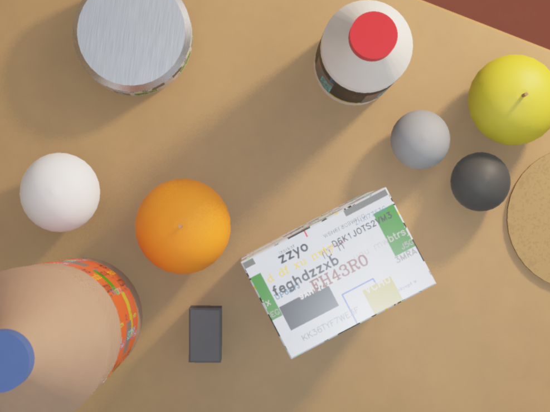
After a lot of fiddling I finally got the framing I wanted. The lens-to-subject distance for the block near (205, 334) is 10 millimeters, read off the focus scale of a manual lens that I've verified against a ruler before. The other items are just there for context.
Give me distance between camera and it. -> That 10 millimeters doesn't fit this picture. I'd estimate 885 millimeters.
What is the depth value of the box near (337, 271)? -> 749 millimeters
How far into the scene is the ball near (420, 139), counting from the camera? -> 882 millimeters
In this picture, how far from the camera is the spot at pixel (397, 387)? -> 922 millimeters
